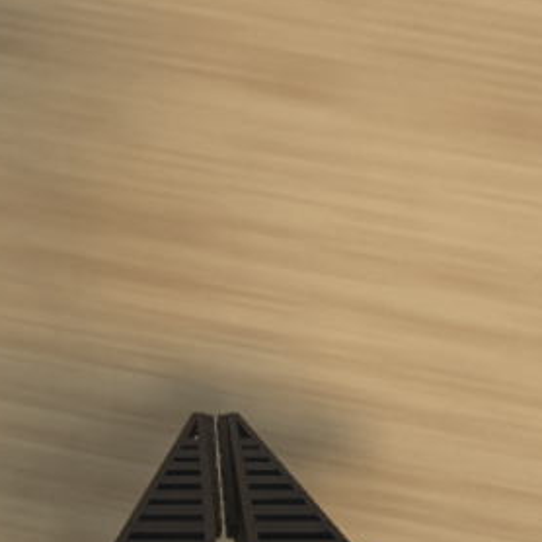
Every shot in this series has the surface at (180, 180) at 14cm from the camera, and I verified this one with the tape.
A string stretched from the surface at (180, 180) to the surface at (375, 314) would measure 6.3cm.
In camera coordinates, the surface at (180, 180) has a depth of 14cm.
